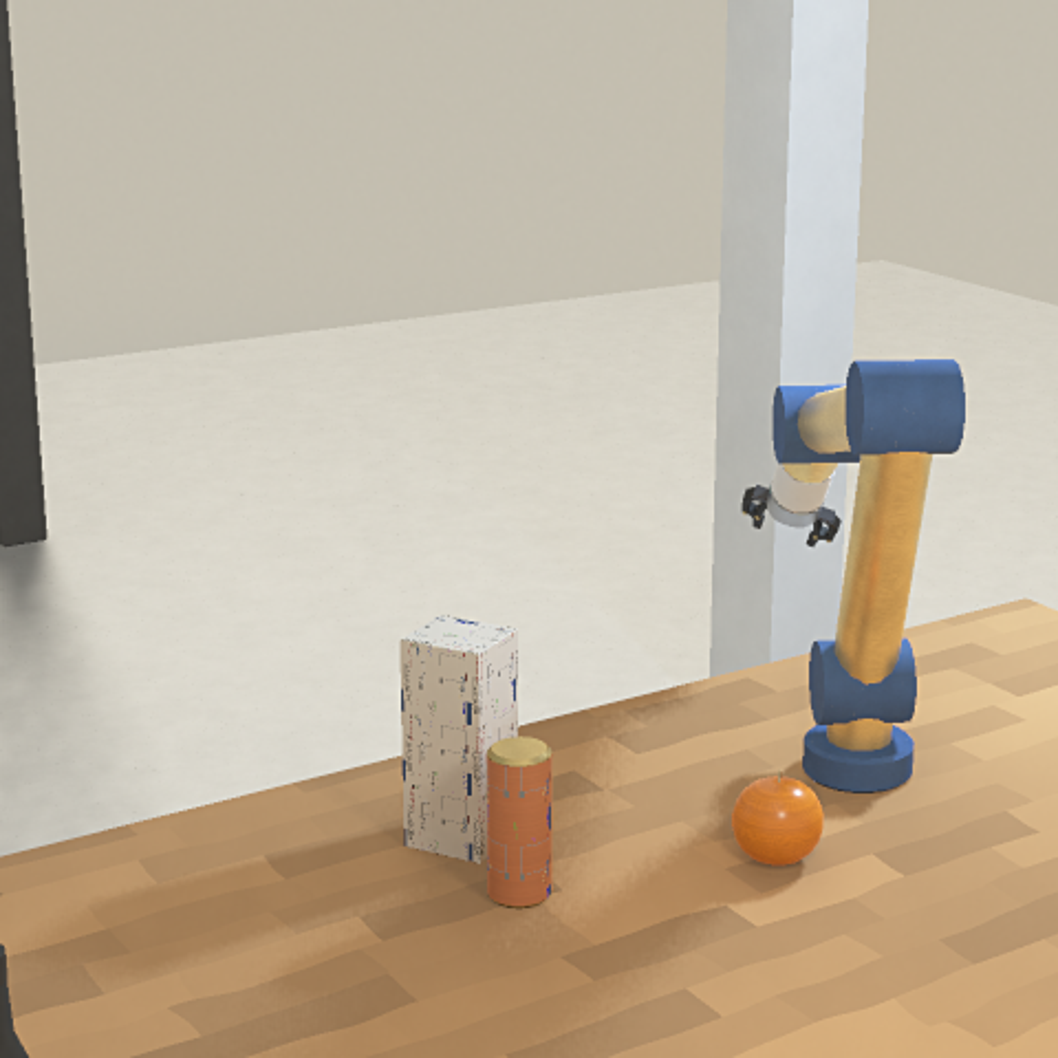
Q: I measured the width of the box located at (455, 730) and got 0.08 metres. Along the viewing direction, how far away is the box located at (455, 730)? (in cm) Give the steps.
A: True span ≈ 8.0 cm (from the question)
Opposite edges: (402, 739), (501, 739)
Apparent span = 501 − 402 = 99 px
Focal length ≈ 2160 px
Depth = focal length × true span / apparent span = 2160 × 8.0 / 99 = 174.5 cm
